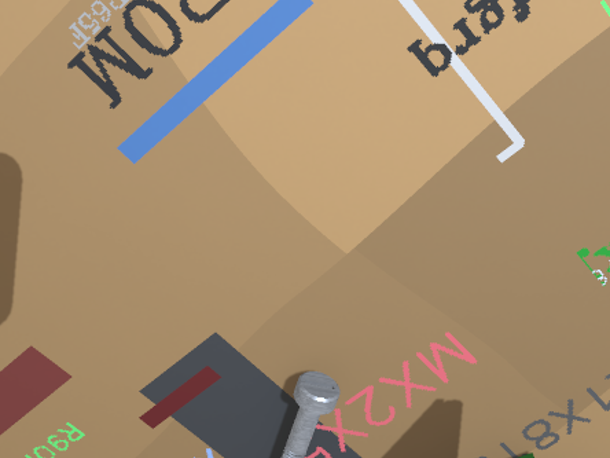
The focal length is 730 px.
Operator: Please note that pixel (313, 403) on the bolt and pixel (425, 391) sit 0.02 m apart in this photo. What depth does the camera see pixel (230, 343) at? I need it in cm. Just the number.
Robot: 11.3
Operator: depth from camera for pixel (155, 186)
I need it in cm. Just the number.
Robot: 10
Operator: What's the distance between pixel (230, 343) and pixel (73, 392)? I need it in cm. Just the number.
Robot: 2.6
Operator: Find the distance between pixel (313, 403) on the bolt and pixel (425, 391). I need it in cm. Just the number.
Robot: 2
